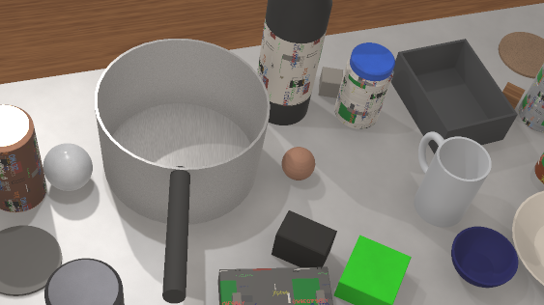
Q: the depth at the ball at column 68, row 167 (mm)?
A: 891 mm.
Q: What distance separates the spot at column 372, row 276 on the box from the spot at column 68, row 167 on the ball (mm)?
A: 374 mm.
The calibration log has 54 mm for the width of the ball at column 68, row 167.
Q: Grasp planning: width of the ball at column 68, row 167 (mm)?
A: 54 mm.
